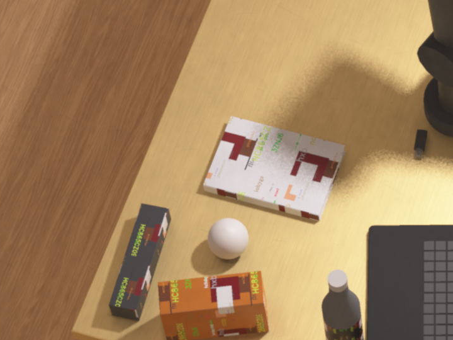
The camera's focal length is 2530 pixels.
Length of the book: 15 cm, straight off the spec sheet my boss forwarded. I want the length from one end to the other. 15 cm
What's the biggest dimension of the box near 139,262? About 14 cm
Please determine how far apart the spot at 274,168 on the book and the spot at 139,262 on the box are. About 21 cm
